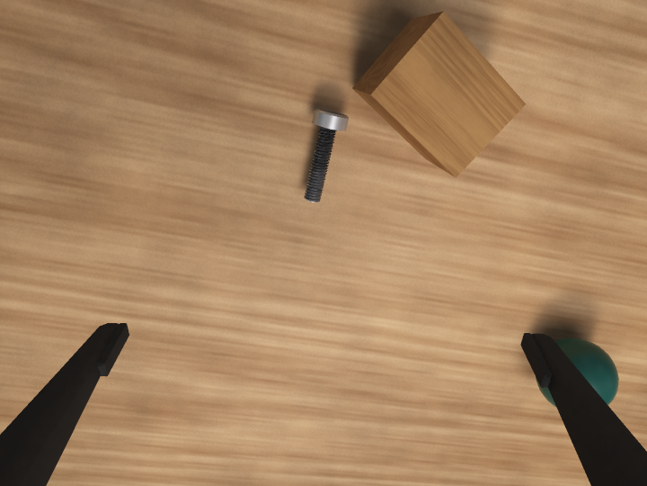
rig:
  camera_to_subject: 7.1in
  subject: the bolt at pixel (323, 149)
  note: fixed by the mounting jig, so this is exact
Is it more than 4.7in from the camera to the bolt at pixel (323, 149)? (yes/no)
Yes
